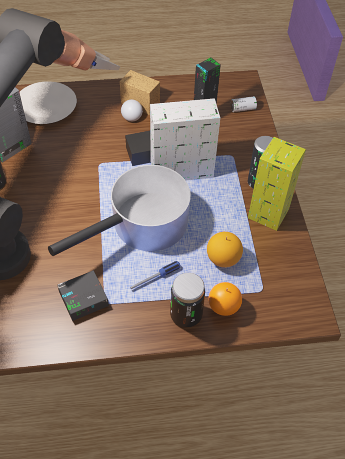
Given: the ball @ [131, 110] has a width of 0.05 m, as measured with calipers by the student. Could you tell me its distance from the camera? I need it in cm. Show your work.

Real size = 5.0 cm (given)
Opposite edges: (121, 110), (142, 110)
Apparent size = 142 - 121 = 21 px
Focal length: about 600 px
Depth = focal length * real size / apparent size = 600 * 5.0 / 21 = 142.9 cm
